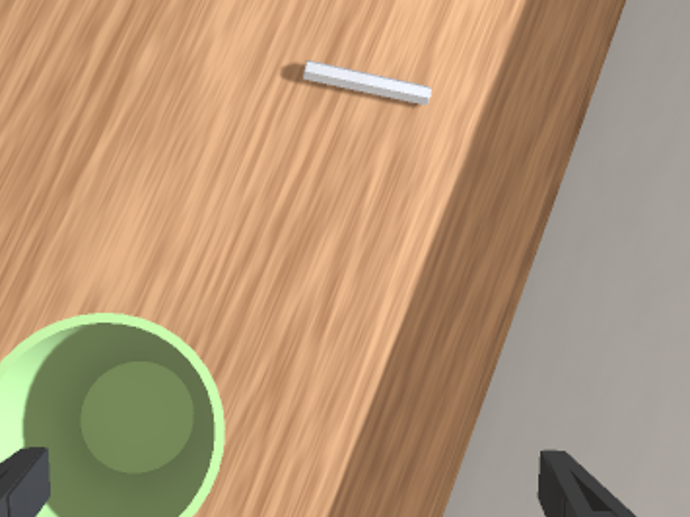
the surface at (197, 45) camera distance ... 40 centimetres.
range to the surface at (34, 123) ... 38.7 centimetres.
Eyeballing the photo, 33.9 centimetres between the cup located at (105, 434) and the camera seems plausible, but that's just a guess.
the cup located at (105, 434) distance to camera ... 37.1 centimetres.
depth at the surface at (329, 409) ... 38.7 centimetres.
